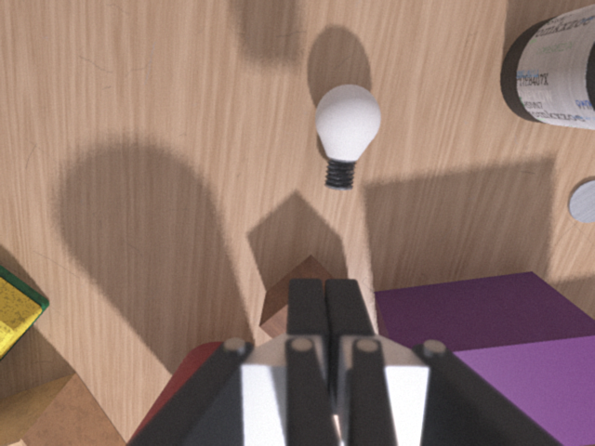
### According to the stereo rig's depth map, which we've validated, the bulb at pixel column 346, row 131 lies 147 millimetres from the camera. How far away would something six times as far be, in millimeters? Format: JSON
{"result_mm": 882}

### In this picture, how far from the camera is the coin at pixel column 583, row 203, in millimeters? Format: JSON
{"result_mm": 178}

